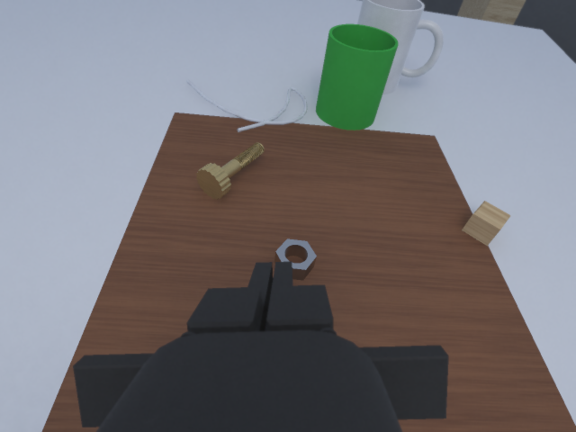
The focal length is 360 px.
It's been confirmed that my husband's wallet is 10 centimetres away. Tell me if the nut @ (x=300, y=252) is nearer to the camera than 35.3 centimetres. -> Yes.
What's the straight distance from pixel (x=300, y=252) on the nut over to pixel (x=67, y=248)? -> The distance is about 16.7 centimetres.
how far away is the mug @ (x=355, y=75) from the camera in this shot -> That's 35.2 centimetres.
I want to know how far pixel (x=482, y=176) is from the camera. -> 36.3 centimetres from the camera.
